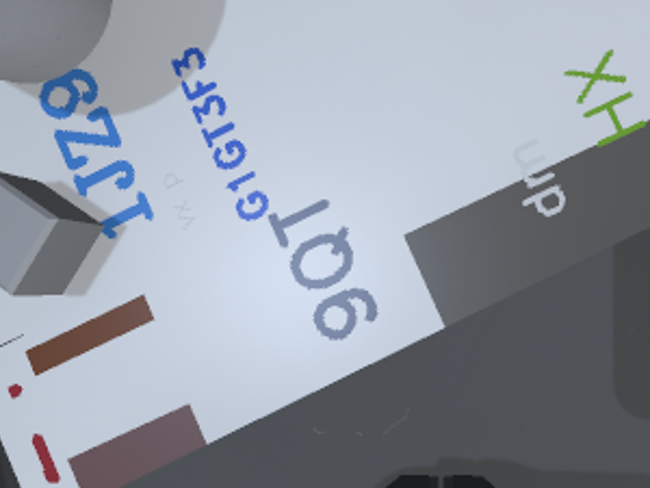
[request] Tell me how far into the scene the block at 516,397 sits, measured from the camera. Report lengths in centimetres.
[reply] 12.3
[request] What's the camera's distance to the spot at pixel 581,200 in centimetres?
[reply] 17.1
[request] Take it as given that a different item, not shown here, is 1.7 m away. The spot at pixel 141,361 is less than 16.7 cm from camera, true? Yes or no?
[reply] no
